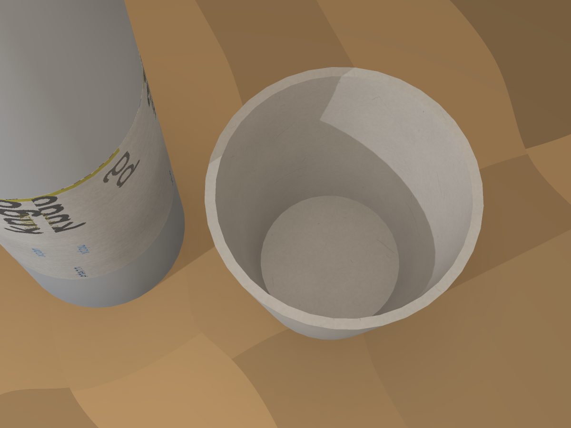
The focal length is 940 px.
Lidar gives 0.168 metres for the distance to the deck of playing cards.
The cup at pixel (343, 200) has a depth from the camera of 0.341 metres.
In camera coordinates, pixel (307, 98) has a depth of 0.285 metres.
